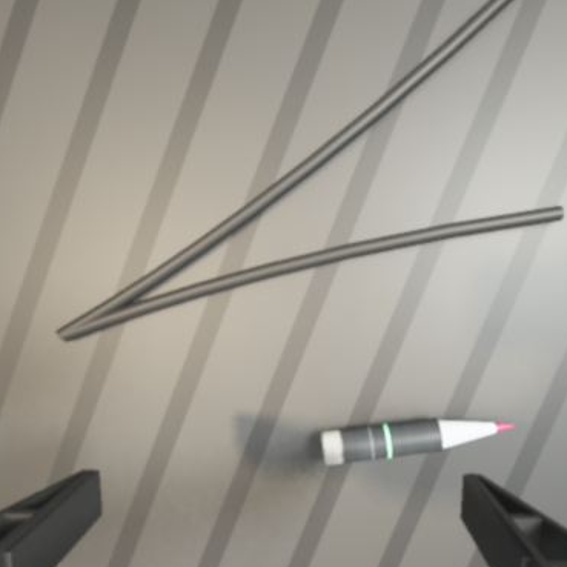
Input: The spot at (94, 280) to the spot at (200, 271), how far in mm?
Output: 49 mm
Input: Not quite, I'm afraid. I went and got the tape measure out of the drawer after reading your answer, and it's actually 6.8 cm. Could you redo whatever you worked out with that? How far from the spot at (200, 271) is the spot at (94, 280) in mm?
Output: 68 mm
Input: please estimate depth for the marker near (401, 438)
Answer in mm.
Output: 244 mm
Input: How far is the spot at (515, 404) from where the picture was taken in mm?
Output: 257 mm
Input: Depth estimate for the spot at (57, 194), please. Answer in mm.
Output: 285 mm
